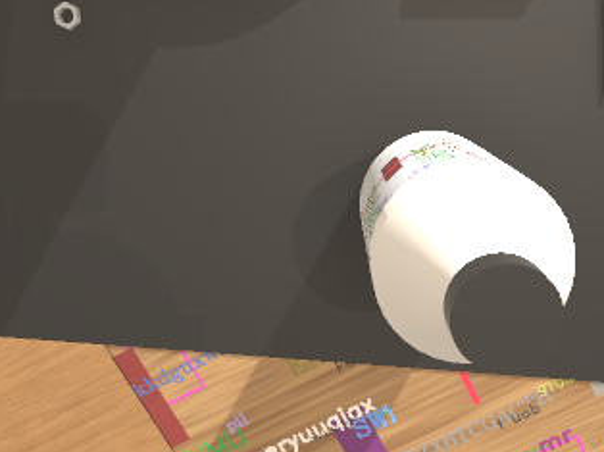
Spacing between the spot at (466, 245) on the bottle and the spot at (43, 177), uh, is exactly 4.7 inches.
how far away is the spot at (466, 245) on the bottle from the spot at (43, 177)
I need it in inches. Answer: Using the given value, 4.7 inches.
